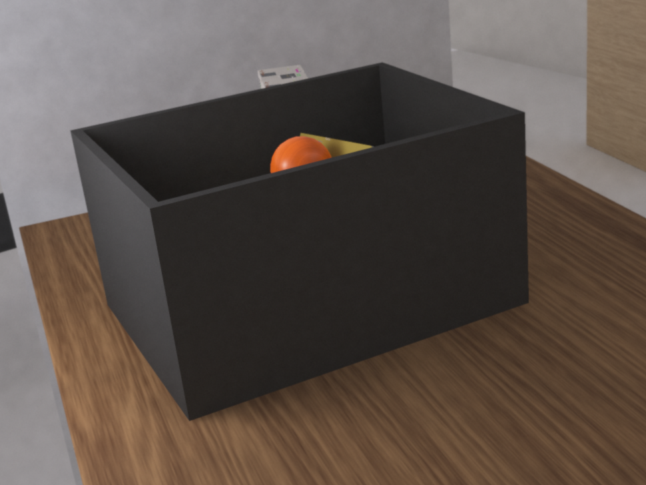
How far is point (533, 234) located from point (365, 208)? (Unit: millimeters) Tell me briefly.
Estimated: 381 mm.
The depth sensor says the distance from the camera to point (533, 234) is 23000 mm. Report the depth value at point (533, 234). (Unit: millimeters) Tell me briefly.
I think there's been a mix-up: it looks like 1280 mm, not 23000 mm.
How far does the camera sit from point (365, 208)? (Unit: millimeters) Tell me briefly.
Its depth is about 976 mm.
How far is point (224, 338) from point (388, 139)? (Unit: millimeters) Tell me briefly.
Estimated: 443 mm.
